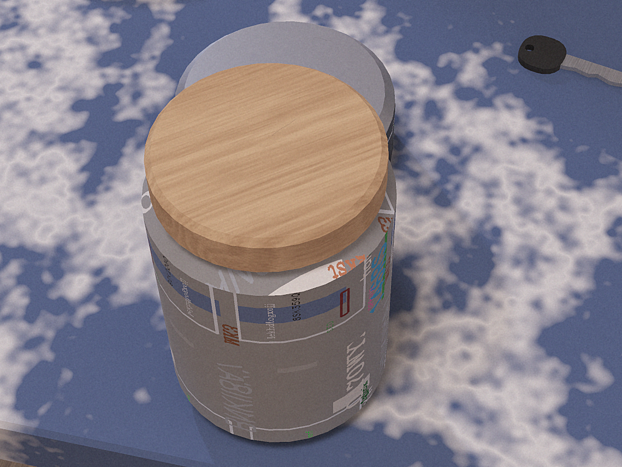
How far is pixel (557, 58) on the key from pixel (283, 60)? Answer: Roughly 12.3 centimeters in a straight line.
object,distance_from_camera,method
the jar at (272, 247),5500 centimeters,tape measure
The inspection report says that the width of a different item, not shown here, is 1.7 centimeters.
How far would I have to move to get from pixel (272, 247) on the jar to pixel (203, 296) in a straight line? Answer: I get 3.3 centimeters.
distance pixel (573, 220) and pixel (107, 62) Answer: That's roughly 20.9 centimeters.
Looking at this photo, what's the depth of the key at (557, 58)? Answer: Somewhere near 51.1 centimeters.
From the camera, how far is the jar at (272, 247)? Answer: About 31.9 centimeters, going by the photo. Is 5500 centimeters a typo?
